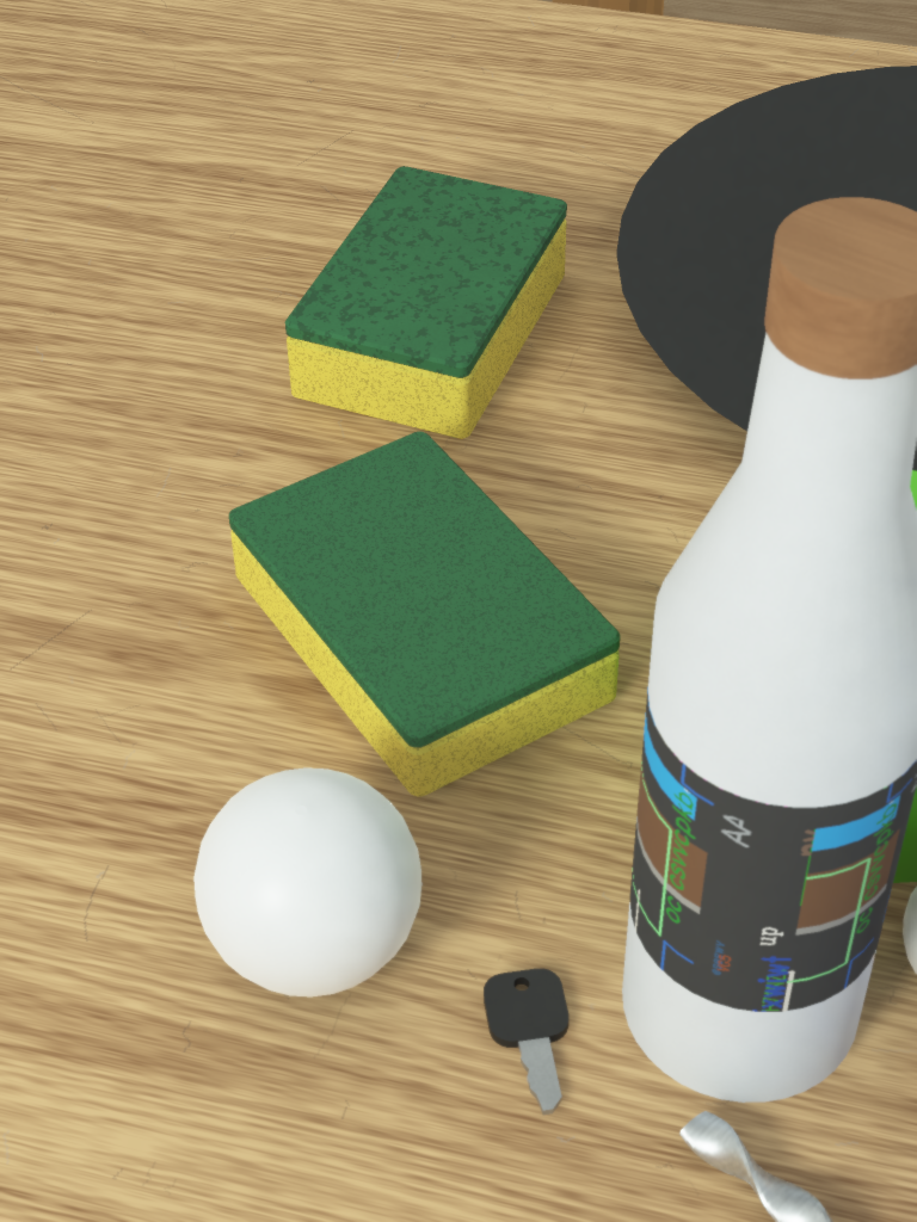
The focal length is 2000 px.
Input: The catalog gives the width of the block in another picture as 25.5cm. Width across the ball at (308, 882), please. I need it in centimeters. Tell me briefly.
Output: Around 5.5cm, I'd say.
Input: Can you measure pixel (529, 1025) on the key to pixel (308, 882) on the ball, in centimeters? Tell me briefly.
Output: I'd say 7.2cm.
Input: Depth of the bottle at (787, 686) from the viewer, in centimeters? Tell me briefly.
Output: It's about 38.5cm away.
